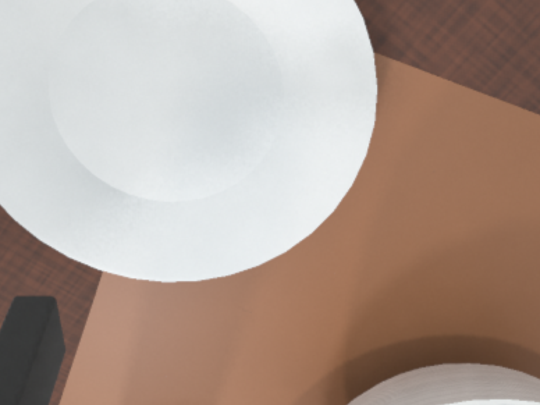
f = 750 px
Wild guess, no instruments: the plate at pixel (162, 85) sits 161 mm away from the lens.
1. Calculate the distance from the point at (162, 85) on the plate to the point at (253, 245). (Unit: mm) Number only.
91
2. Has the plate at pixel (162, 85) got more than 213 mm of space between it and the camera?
yes
